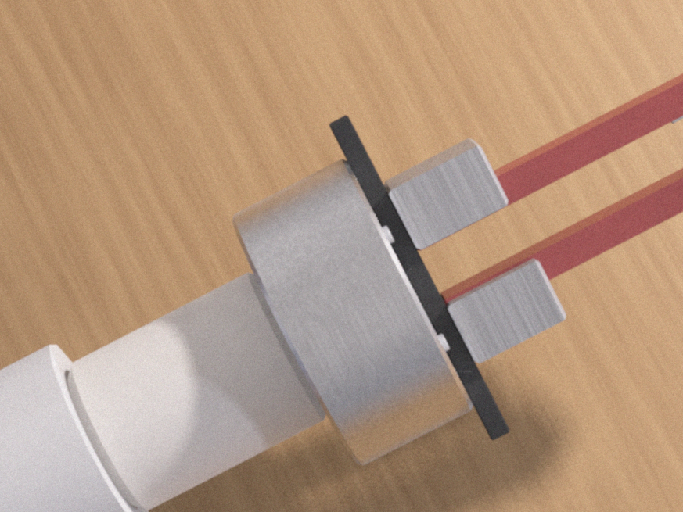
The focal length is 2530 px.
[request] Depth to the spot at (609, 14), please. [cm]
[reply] Approx. 83.5 centimeters.
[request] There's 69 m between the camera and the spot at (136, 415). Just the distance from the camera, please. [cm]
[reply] I think there's been a mix-up: it looks like 69.3 centimeters, not 69 m.
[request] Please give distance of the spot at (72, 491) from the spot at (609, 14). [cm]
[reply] Approx. 26.2 centimeters.
